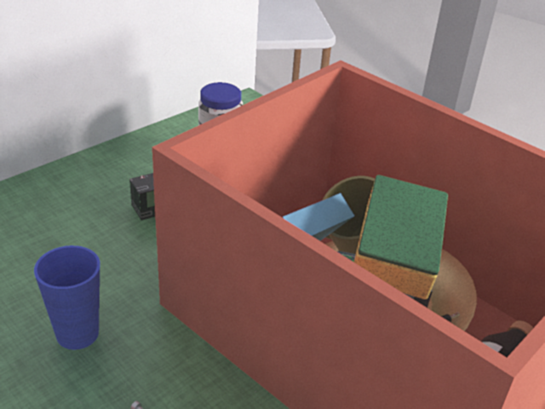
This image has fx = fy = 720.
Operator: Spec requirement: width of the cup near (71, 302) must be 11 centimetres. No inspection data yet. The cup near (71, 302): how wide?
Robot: About 5.7 centimetres.
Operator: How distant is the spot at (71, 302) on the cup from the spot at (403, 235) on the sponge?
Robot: About 34.1 centimetres.
